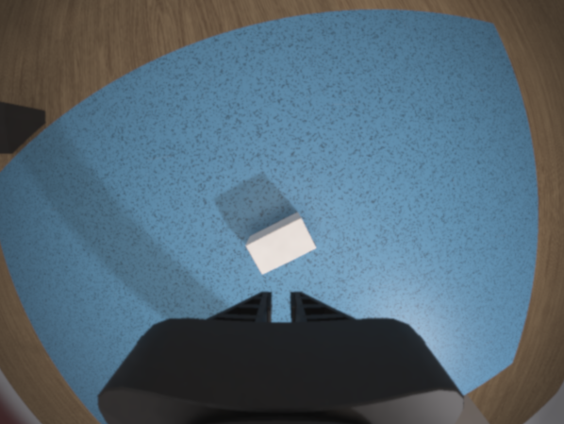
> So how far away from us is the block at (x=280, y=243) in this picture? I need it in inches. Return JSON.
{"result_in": 9.8}
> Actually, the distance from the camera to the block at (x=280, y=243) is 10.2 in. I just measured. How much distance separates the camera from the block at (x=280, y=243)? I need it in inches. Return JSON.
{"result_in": 10.2}
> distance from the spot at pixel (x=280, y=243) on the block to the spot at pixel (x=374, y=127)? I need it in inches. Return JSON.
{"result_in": 7.3}
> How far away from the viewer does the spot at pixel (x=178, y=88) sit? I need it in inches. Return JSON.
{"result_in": 10.8}
